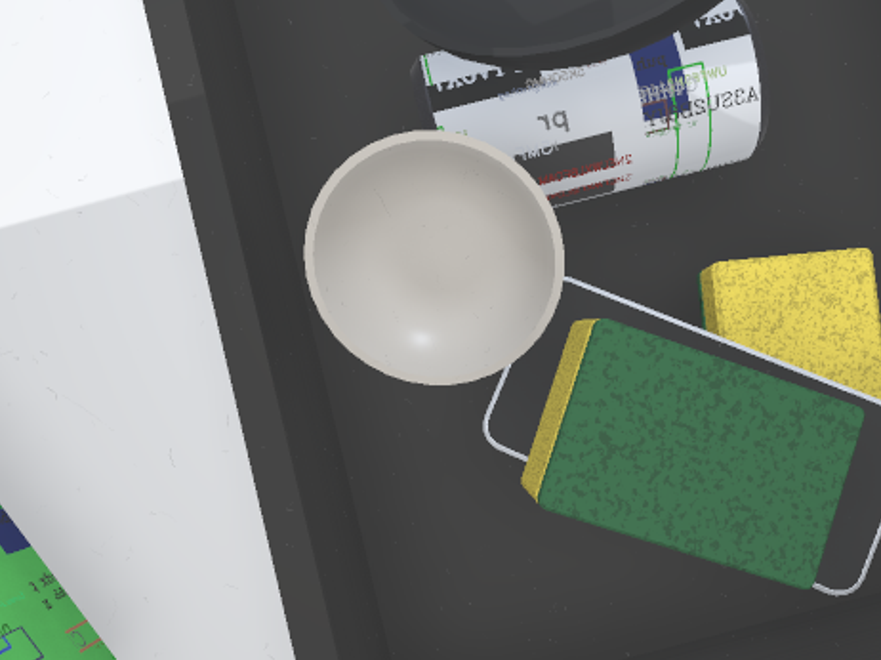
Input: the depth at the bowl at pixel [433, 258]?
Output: 11.6 in
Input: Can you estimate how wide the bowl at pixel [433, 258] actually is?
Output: 3.3 in
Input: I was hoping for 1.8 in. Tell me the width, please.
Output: 3.3 in
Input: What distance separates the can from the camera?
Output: 11.2 in
